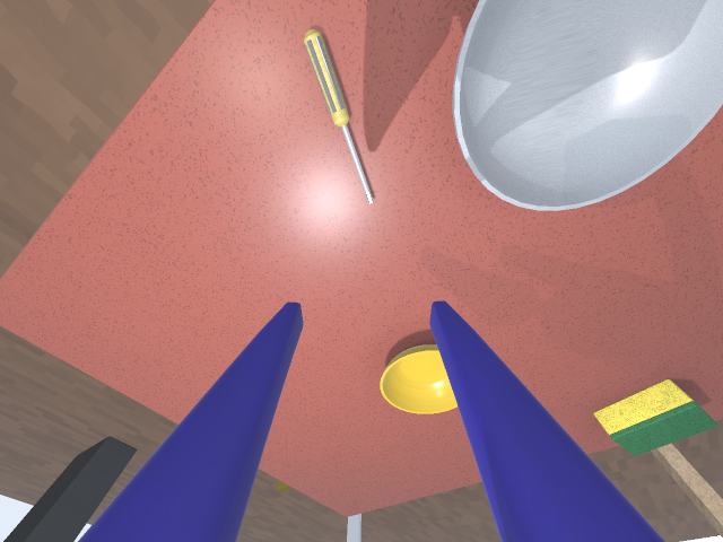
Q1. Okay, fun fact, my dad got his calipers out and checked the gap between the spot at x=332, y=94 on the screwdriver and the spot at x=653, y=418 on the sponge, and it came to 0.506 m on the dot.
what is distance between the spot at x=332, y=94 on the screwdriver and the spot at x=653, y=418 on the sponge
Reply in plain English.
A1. Using the given value, 0.506 m.

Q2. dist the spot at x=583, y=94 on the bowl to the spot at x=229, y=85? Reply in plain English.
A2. It comes to 0.253 m.

